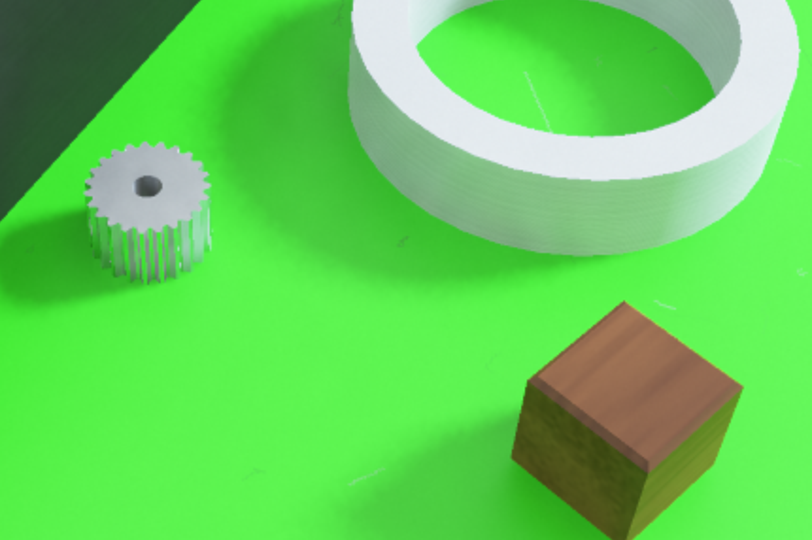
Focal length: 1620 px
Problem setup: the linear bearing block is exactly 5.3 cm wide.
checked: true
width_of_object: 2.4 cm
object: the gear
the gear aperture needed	2.4 cm.
